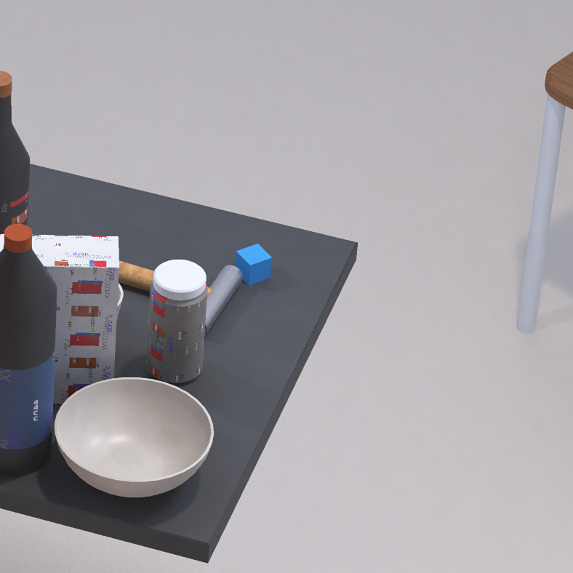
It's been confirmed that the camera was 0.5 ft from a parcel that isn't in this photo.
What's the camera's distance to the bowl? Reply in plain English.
The camera sees the bowl at a depth of 14.2 ft.
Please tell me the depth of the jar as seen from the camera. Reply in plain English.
Seen from the camera, the jar lies at a depth of 14.2 ft.
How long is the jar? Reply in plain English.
The true length of the jar, not its pixel size, is 0.5 ft.
